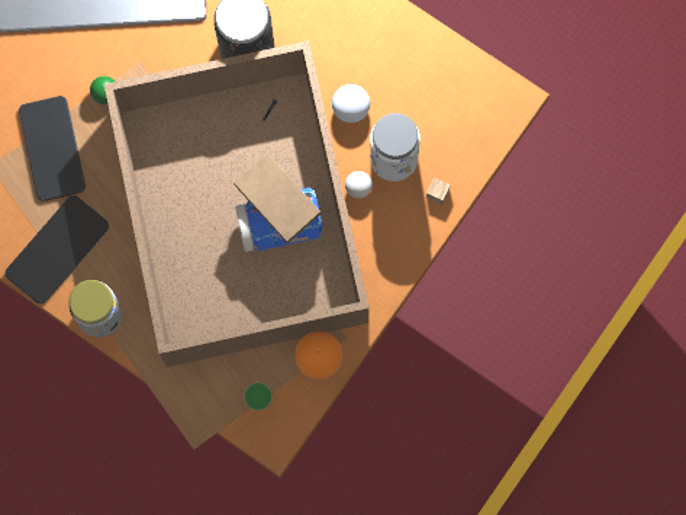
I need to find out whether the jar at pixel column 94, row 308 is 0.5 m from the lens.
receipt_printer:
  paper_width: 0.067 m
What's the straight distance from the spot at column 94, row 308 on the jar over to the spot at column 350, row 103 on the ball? Roughly 0.5 m
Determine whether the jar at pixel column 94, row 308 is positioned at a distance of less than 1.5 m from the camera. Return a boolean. False
